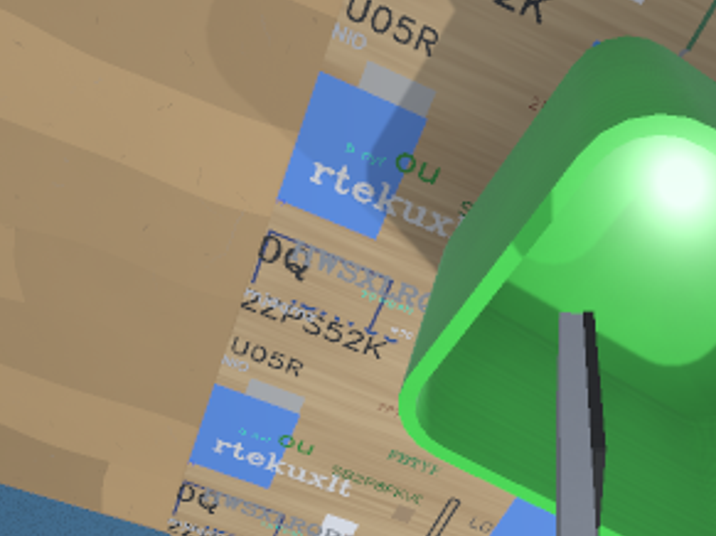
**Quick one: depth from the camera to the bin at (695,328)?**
about 23 centimetres

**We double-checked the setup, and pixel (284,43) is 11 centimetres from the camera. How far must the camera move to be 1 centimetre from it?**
10 centimetres

